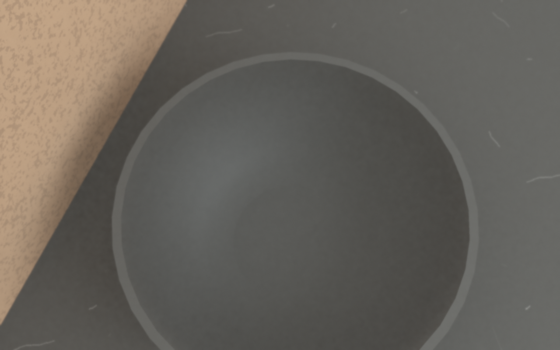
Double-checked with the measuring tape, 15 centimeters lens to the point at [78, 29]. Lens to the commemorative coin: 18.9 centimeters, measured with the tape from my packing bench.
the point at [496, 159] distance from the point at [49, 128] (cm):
13.2
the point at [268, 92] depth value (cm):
17.4
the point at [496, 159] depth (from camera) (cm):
19.1
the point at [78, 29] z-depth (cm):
15
